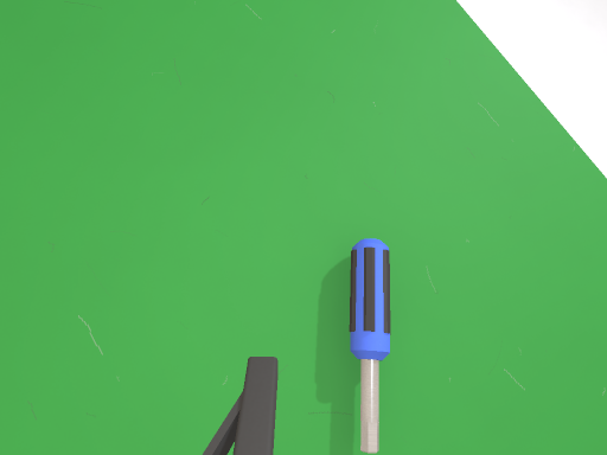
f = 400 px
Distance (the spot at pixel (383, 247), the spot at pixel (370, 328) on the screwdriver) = 3.4 centimetres.
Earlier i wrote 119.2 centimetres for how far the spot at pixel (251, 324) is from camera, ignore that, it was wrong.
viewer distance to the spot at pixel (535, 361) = 17.7 centimetres.
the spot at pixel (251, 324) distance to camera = 16 centimetres.
